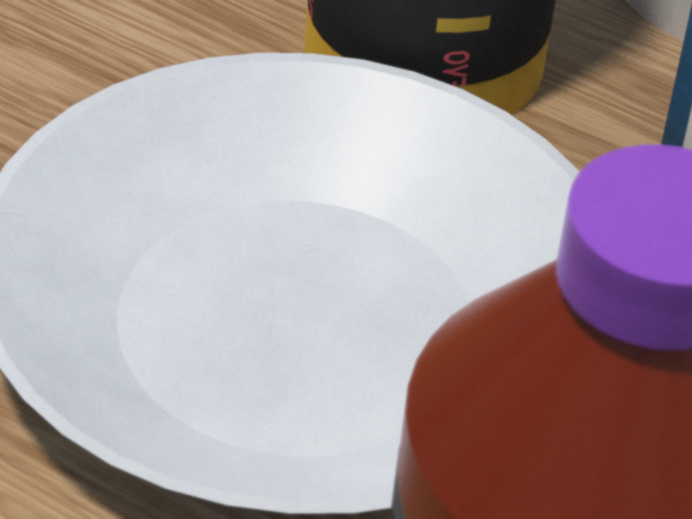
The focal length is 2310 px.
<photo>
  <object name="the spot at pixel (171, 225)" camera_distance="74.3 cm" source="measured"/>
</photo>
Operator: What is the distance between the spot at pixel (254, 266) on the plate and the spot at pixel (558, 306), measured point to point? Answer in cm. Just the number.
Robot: 26.6
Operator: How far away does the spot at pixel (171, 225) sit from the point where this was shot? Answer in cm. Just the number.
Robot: 74.3
